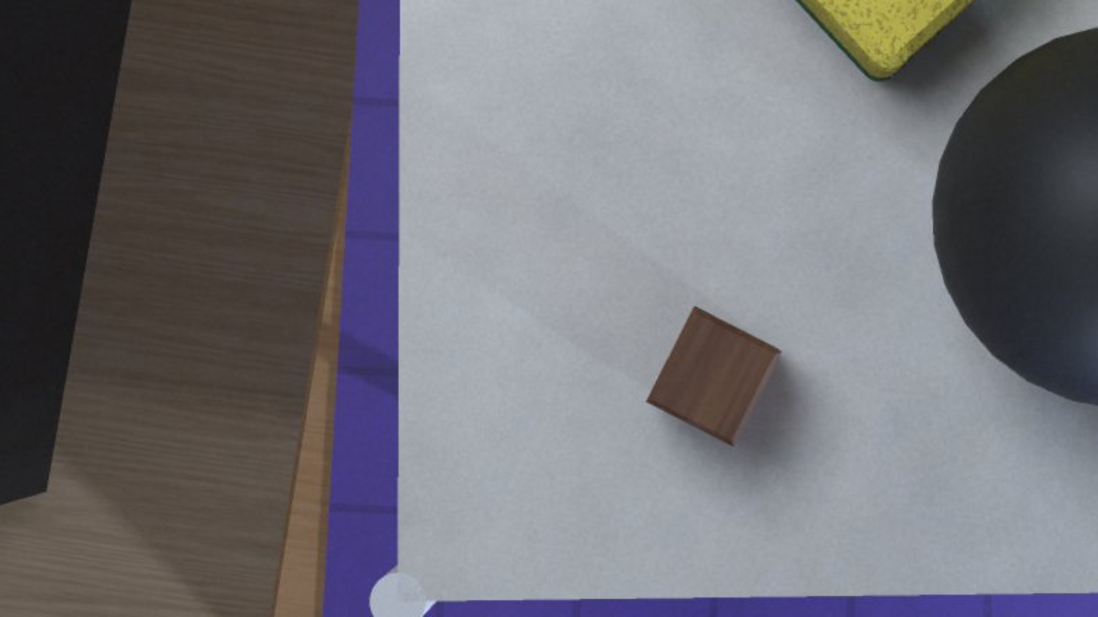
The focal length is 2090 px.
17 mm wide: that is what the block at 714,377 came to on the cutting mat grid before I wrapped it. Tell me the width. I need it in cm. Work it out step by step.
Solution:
Actual span ≈ 1.7 cm, as given
Answer: 1.7 cm
